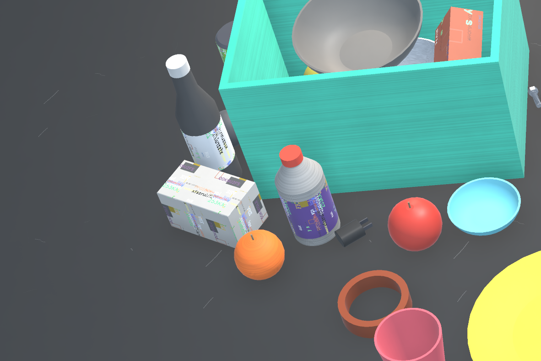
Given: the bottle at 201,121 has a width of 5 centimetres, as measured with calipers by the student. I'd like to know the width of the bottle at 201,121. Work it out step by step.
Actual size ~ 5.0 cm (as stated)
So the width is 5.0 cm.
